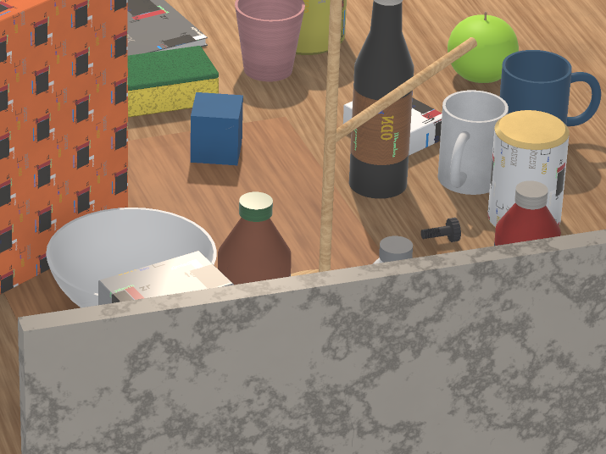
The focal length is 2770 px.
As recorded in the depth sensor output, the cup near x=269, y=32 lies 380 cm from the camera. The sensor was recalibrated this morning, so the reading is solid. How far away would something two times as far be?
760 cm.
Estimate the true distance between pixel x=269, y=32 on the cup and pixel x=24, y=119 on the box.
Approx. 60 cm.
